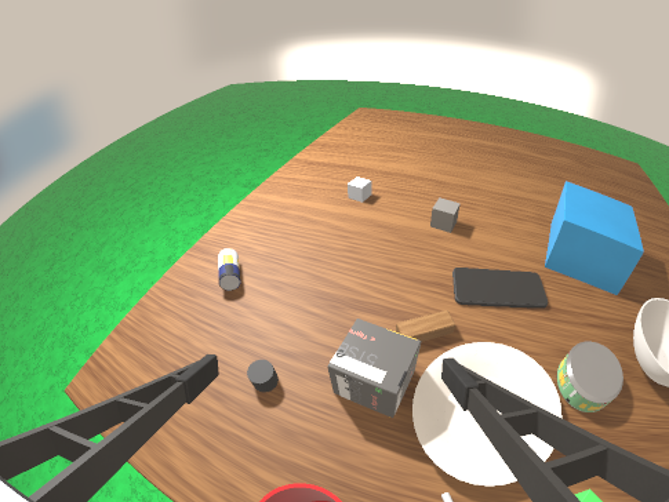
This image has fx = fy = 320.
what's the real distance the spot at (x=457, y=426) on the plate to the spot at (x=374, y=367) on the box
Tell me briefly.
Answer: Around 4.5 in, point to point.
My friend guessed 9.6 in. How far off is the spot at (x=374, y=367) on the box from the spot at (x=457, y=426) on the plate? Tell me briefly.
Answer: Straight line: 4.5 in.
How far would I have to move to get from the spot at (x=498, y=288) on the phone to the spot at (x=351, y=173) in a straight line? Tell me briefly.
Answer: ~16.7 in
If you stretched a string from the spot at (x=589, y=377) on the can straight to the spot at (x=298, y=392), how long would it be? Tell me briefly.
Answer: It comes to 13.1 in.
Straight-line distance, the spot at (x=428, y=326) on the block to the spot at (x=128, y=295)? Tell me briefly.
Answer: About 59.3 in, straight-line.
